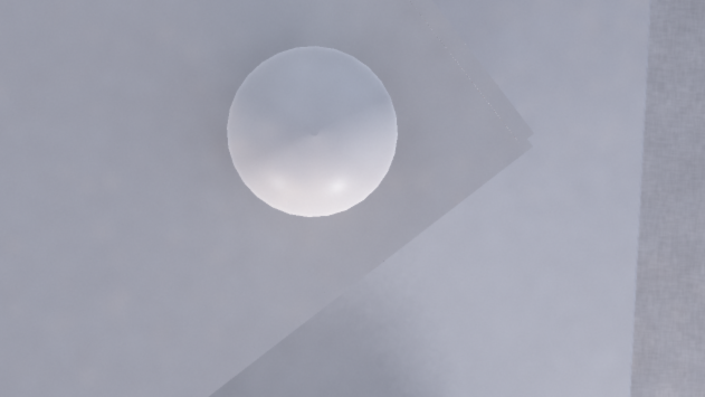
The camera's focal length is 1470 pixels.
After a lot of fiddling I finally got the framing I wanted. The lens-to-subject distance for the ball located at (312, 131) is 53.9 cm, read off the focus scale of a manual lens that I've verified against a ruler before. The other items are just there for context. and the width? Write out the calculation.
Depth = 53.9 cm (your figure)
Endpoints: (252, 71), (371, 190)
Apparent size = sqrt((371 - 252)^2 + (190 - 71)^2) = 168 px
Physical size = depth * apparent size / focal length = 53.9 * 168 / 1470 = 6.2 cm
